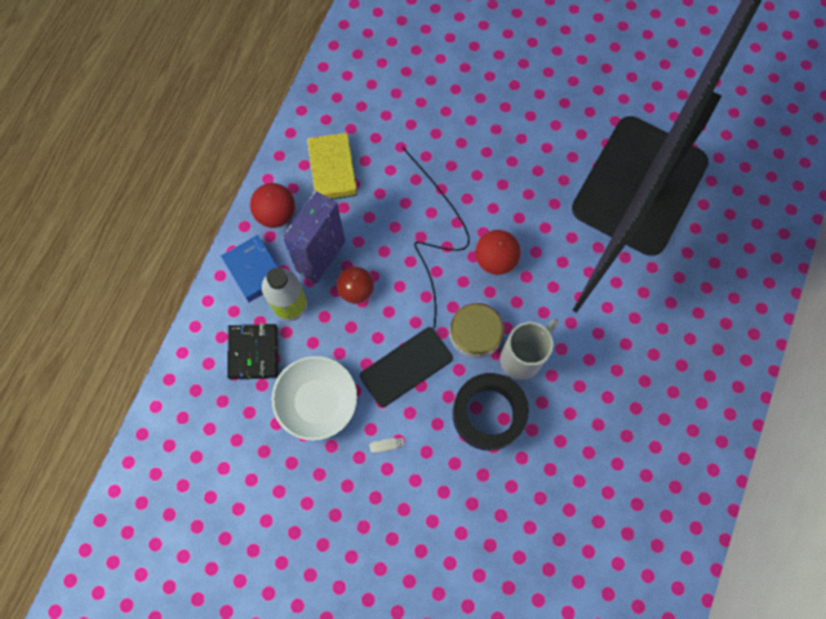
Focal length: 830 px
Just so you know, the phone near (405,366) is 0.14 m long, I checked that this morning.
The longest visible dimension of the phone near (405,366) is 0.14 m.
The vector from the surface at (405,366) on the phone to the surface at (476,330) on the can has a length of 0.12 m.
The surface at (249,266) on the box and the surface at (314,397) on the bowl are 0.23 m apart.
